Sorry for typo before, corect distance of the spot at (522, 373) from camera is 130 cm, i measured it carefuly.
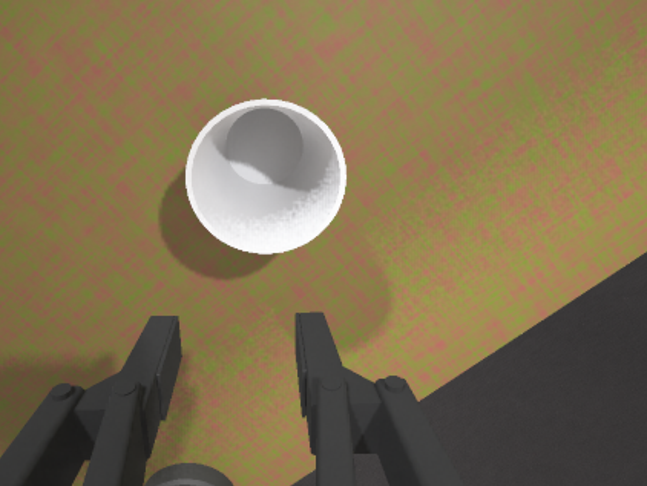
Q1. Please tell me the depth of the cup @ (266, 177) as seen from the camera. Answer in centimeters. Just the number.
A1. 27.1

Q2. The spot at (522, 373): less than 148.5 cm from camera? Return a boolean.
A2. True

